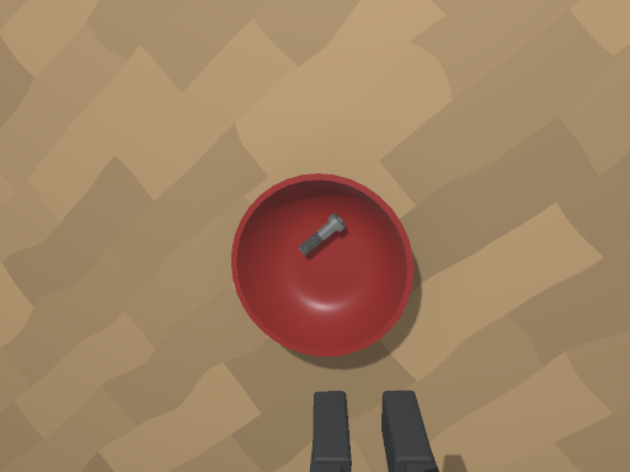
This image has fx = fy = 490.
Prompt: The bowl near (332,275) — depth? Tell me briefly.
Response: It's about 0.256 metres away.

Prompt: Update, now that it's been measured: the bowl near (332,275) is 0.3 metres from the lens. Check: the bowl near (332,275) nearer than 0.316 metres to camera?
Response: yes

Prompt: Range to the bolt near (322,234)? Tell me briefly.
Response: The depth is 0.287 metres.

